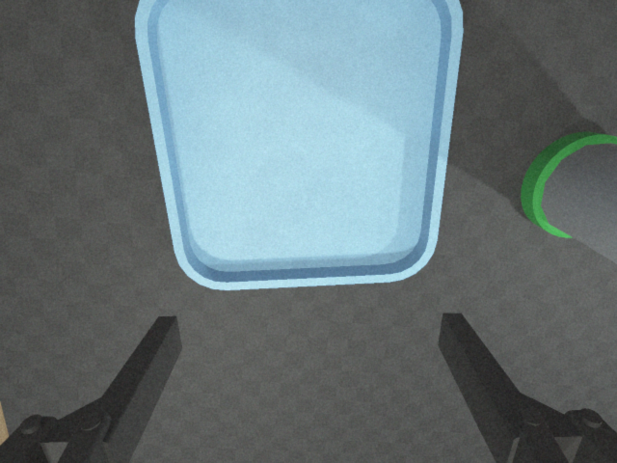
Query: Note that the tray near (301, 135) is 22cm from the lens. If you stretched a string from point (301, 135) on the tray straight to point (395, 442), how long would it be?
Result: About 29cm
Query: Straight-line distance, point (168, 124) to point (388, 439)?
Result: About 32cm
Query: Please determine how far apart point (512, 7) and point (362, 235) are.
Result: About 15cm
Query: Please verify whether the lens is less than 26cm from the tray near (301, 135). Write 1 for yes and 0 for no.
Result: 1
